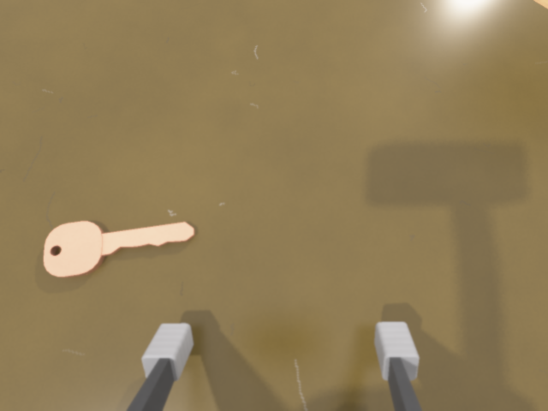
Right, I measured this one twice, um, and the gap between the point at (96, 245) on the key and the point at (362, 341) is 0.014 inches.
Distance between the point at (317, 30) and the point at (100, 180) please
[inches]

My estimate is 4.9 inches.

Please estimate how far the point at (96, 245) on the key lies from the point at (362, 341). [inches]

I think there's been a mix-up: it looks like 4.1 inches, not 0.014 inches.

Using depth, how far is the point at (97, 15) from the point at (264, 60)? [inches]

Just about 3.4 inches.

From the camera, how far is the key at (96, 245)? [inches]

It's about 5.5 inches away.

